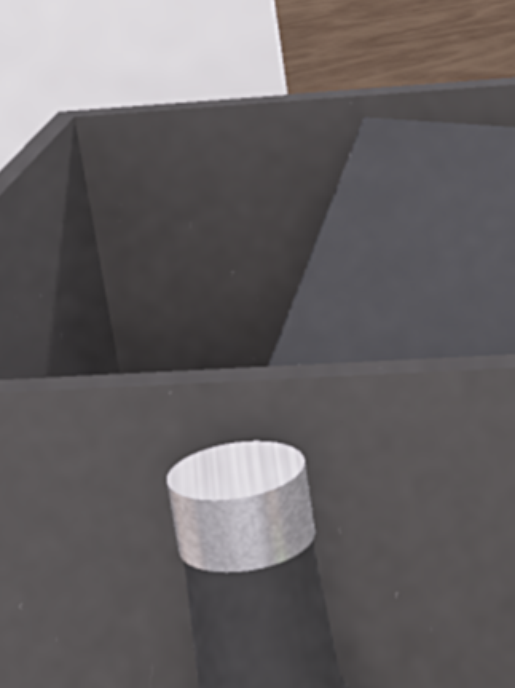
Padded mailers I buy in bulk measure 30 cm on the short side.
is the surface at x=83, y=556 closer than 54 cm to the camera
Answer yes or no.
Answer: no
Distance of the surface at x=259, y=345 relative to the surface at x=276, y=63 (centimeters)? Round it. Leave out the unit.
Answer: 160
